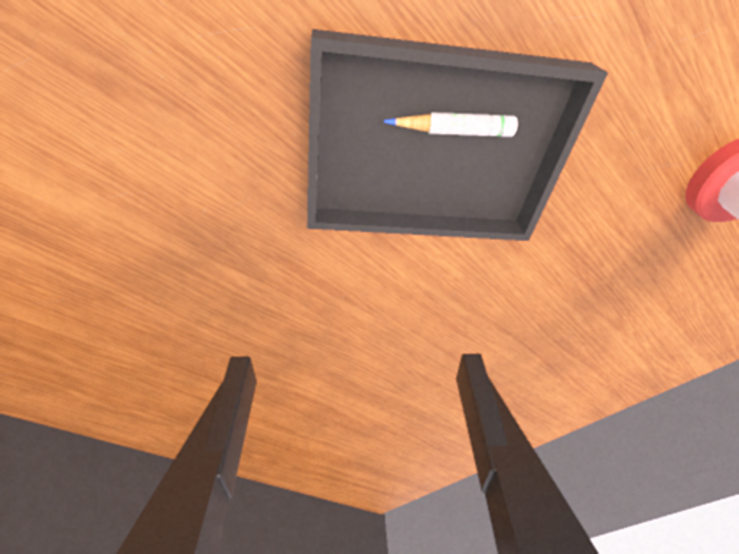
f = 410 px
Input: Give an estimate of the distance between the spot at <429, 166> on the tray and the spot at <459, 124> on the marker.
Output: 0.051 meters
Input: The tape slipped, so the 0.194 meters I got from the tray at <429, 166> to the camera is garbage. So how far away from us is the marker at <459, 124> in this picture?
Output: 0.337 meters
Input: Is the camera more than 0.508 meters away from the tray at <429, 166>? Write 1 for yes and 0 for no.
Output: 0
